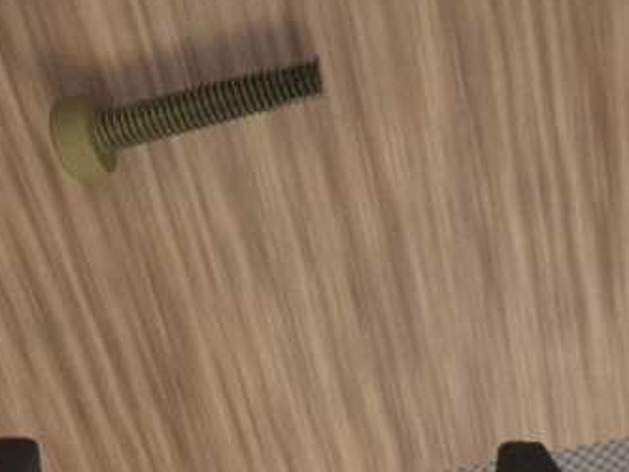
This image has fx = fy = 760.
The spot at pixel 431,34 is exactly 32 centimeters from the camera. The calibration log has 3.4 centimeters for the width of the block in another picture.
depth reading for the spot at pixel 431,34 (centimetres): 32
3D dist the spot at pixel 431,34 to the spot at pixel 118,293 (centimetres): 18.5
